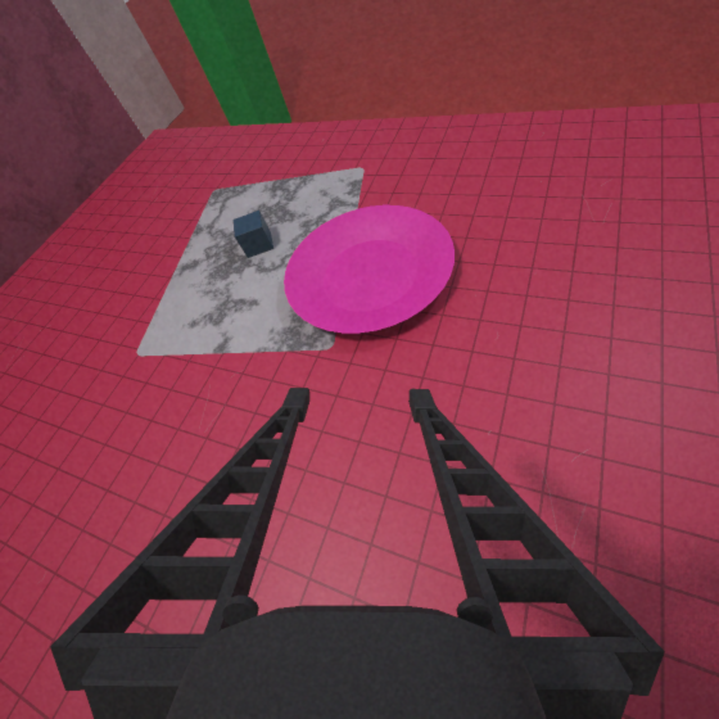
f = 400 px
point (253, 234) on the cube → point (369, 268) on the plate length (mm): 167
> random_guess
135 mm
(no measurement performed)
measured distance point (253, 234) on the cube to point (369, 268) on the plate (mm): 167
